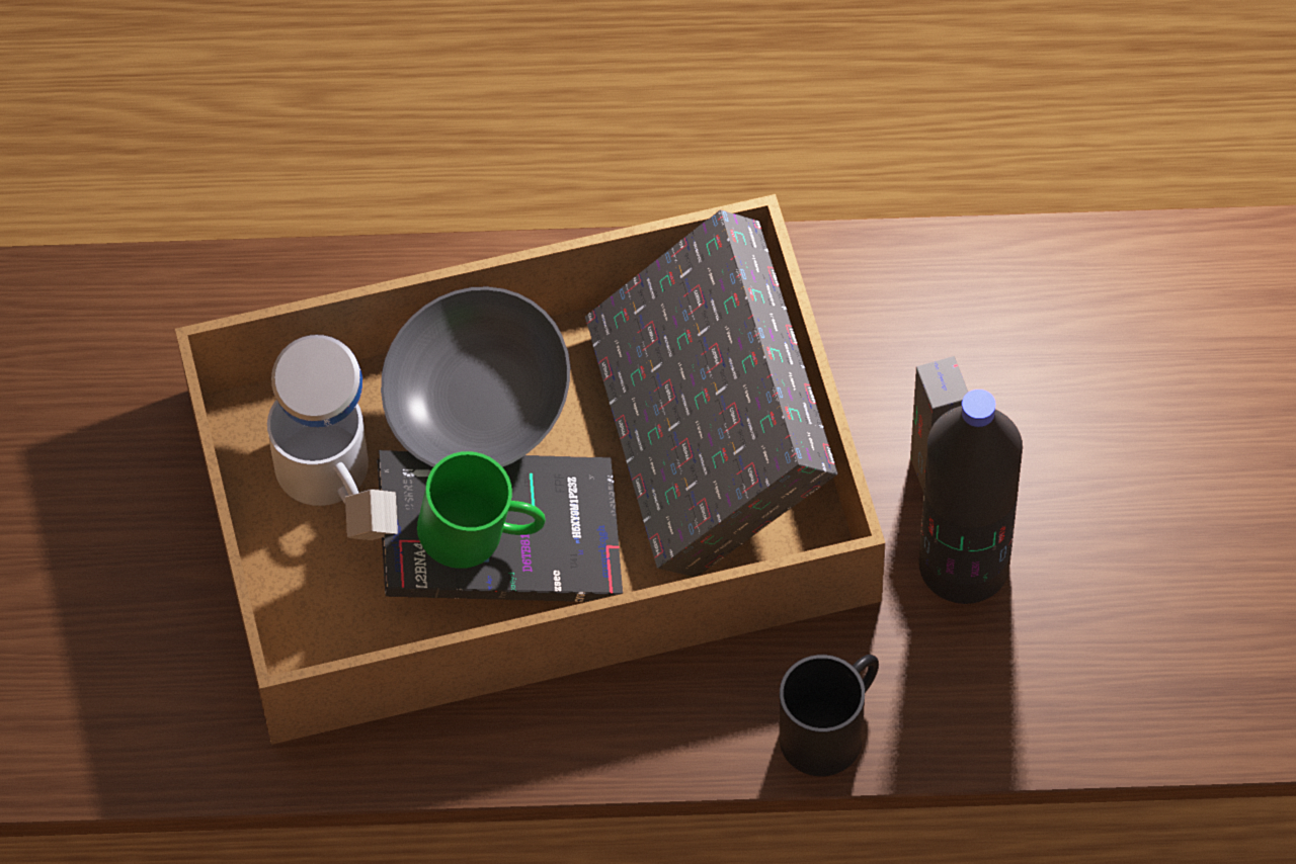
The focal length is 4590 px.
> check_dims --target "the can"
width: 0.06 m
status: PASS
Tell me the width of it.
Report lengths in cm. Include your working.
Real span = 6.0 cm, as given
So the width is 6.0 cm.
